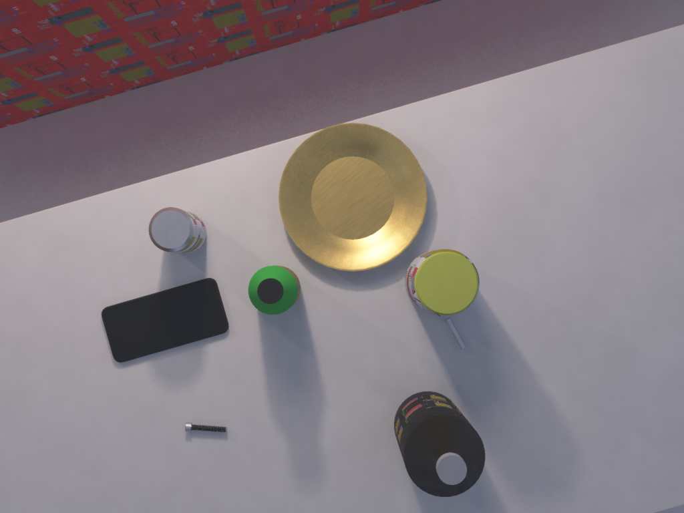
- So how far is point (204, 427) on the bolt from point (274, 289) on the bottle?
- 0.25 m
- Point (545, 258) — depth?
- 1.41 m
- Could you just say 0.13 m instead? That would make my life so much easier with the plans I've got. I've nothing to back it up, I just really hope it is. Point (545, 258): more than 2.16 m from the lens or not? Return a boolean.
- False
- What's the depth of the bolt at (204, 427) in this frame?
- 1.4 m
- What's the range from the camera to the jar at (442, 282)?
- 1.26 m
